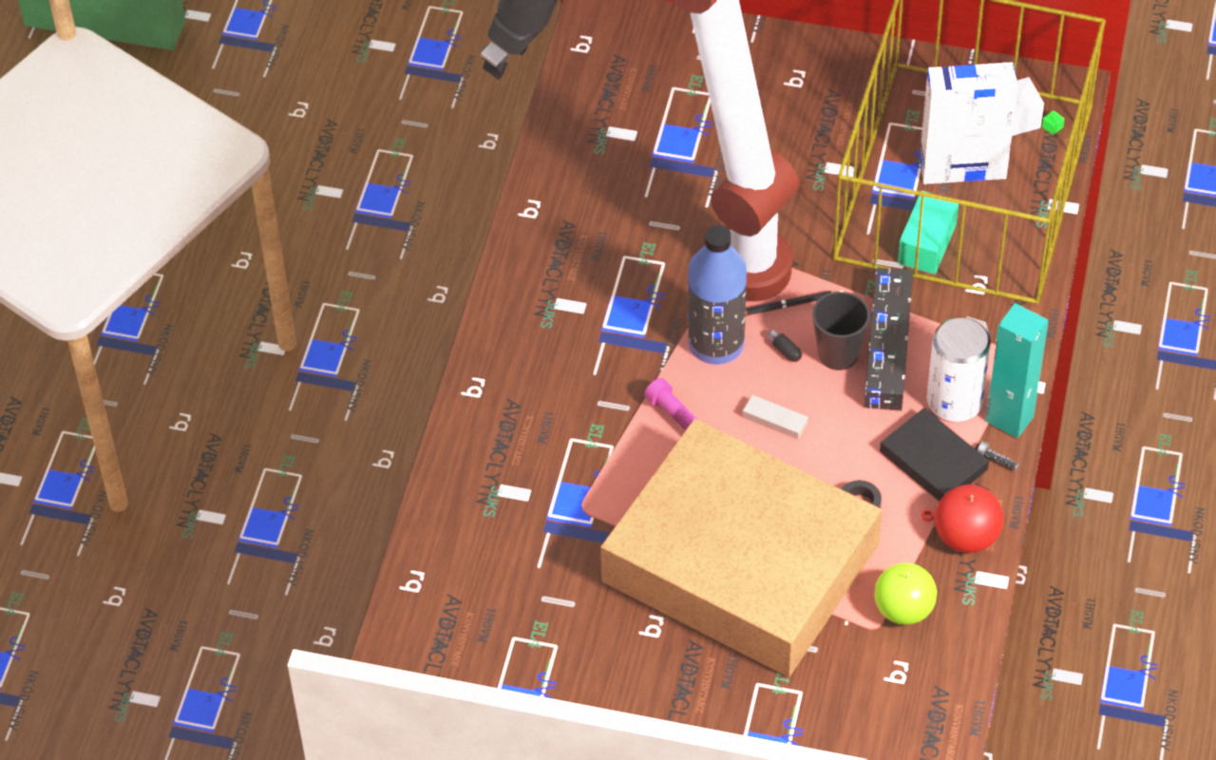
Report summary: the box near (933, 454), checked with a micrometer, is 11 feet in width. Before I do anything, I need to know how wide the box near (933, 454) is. 11 feet can't be right. It looks like about 0.4 feet.
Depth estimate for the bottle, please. 12.2 feet
